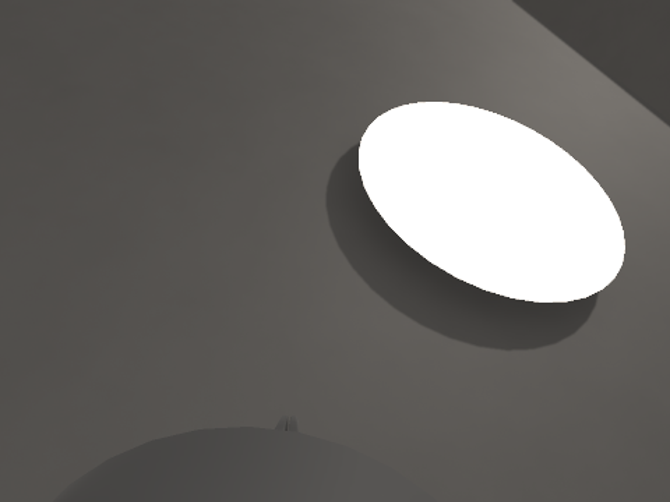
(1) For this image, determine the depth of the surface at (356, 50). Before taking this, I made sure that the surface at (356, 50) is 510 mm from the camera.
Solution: That's 510 mm.
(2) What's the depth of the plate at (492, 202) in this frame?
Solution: It's 391 mm away.
